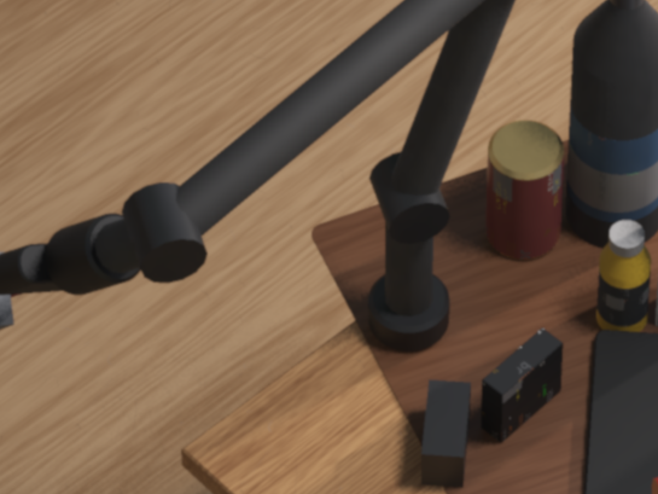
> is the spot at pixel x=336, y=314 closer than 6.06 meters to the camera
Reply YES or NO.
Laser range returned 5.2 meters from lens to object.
YES.
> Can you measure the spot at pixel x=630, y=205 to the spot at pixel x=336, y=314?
Roughly 0.83 meters.
